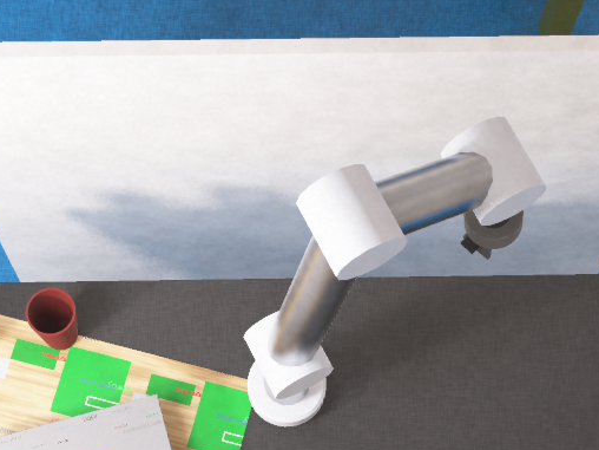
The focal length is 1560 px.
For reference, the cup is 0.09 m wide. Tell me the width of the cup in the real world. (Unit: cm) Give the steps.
Actual size = 9.0 cm (as stated)
Answer: 9.0 cm
